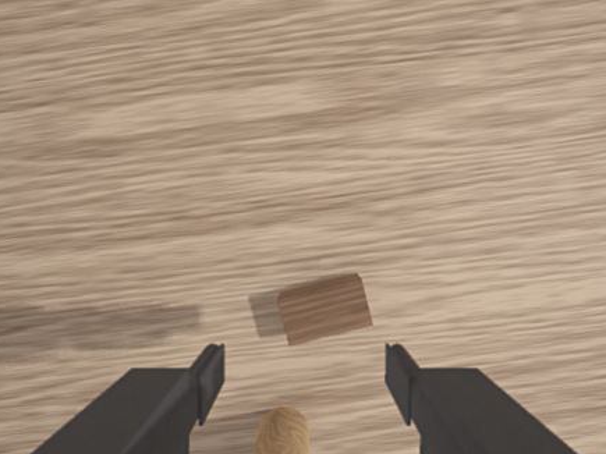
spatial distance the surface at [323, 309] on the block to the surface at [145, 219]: 15 centimetres
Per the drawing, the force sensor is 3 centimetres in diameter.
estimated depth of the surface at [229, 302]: 25 centimetres
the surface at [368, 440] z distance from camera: 25 centimetres
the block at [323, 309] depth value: 22 centimetres
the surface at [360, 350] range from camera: 25 centimetres
